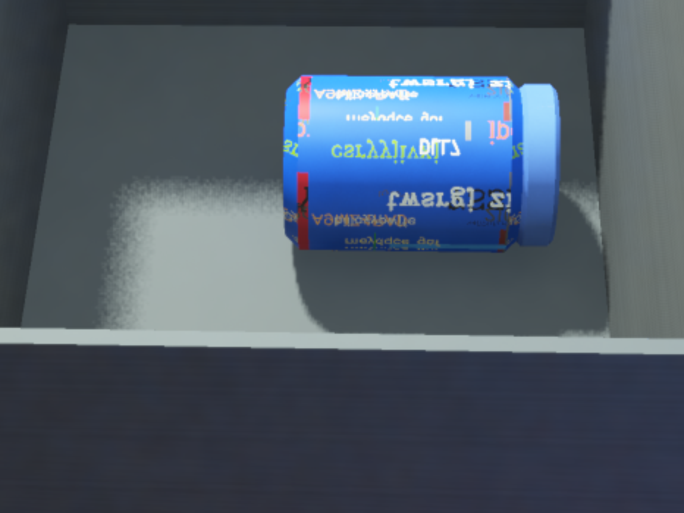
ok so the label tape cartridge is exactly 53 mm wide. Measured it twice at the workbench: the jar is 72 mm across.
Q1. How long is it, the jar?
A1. 112 mm

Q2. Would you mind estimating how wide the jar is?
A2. 72 mm

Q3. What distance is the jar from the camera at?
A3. 806 mm

